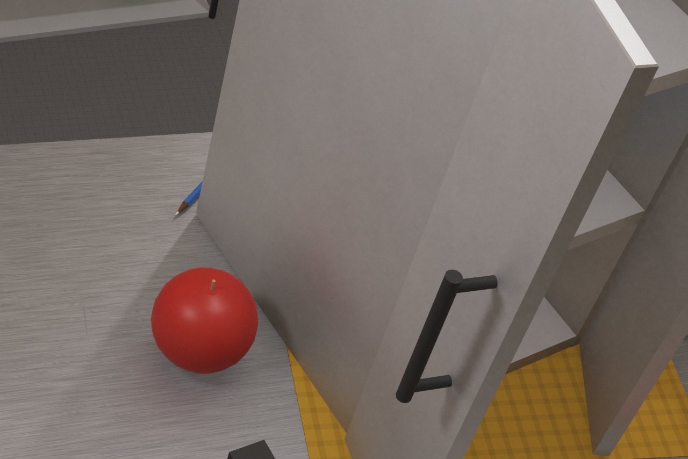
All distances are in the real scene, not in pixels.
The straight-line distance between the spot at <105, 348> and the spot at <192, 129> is 138.8 centimetres.
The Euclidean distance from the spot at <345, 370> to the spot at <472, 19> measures 35.2 centimetres.
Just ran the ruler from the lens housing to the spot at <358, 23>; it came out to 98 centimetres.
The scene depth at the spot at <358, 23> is 98 centimetres.
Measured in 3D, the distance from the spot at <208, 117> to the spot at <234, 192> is 142.8 centimetres.
